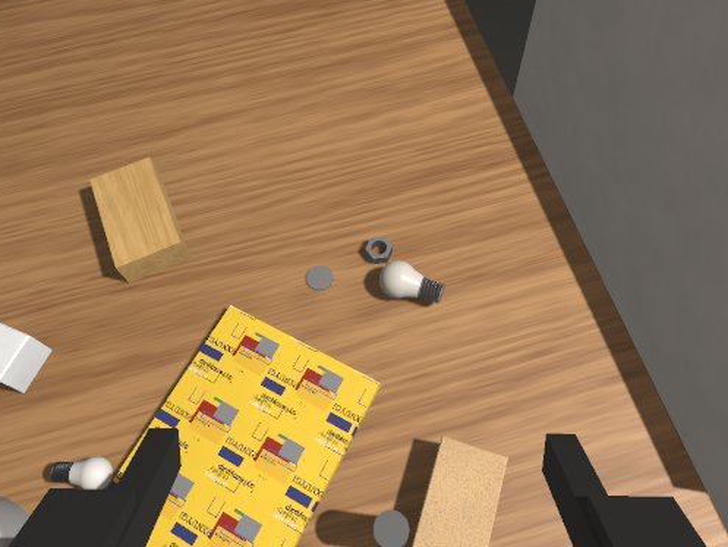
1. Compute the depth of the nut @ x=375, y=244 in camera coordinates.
51.6 cm
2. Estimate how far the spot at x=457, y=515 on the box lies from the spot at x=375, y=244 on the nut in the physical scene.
21.3 cm
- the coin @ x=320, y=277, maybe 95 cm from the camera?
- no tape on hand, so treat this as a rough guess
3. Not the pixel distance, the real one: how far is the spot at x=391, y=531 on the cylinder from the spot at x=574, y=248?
26.6 cm
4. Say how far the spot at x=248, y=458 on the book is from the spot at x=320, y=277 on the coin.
14.7 cm
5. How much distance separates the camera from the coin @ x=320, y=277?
50.9 cm
